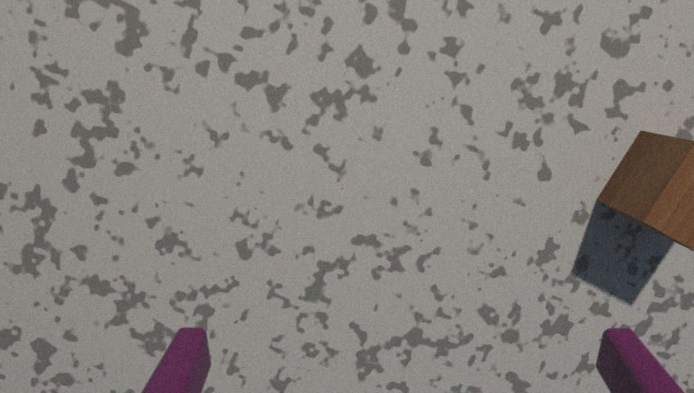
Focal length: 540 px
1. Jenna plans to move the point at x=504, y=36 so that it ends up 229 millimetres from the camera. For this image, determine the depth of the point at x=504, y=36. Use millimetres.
226 millimetres.
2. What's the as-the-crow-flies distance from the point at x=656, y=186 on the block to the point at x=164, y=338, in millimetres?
218 millimetres.
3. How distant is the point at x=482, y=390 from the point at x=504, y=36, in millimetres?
166 millimetres.
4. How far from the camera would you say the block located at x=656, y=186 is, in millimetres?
214 millimetres.
